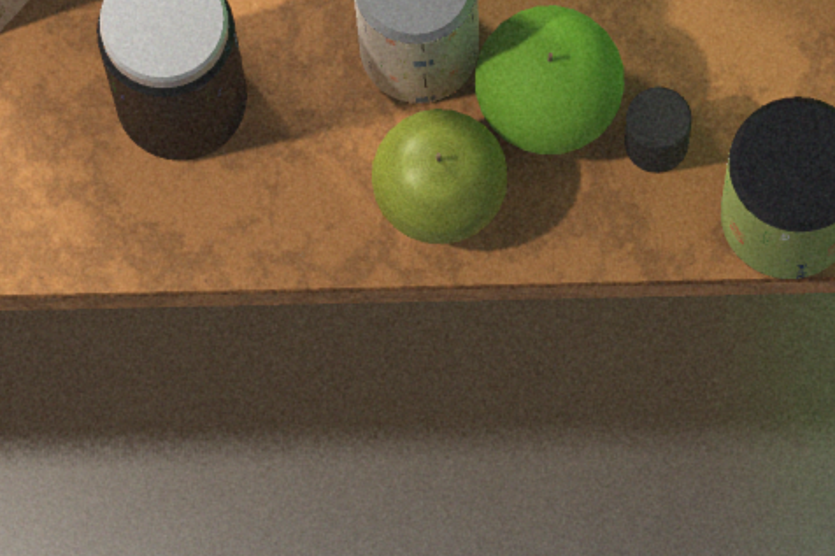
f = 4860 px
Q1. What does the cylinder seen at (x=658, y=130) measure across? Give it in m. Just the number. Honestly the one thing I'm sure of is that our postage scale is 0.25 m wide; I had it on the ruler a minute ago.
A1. 0.04

